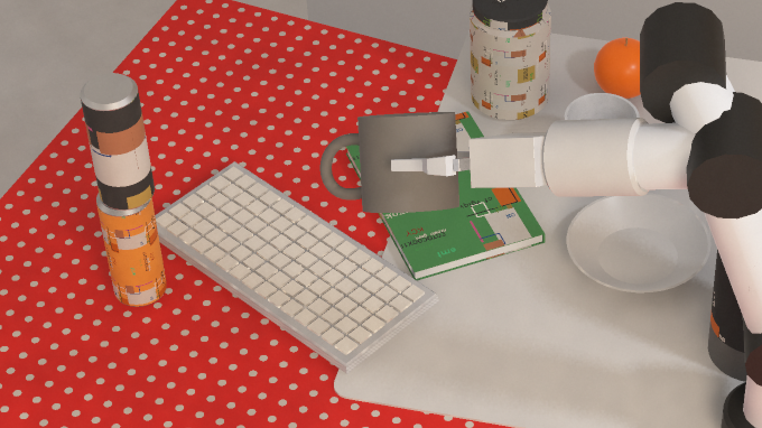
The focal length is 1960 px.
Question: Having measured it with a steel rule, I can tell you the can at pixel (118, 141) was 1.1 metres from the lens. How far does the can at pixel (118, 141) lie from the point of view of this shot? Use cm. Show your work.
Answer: Distance ≈ 110.0 cm (from the question)
There's nothing to calculate: the depth is 110.0 cm.
